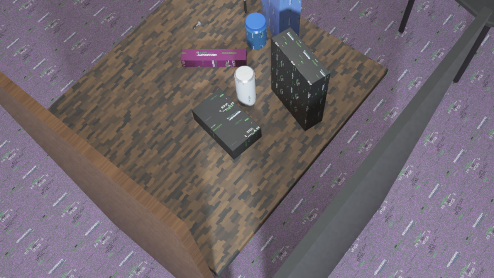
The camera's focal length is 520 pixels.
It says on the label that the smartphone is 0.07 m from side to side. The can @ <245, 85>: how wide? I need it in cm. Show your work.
Depth ~ 137.2 cm
Edge pixels: (236, 87), (255, 85)
Apparent size = sqrt((255 - 236)**2 + (87 - 85)**2) = 19 px
True size = depth * apparent size / focal length = 137.2 * 19 / 520 = 5.0 cm
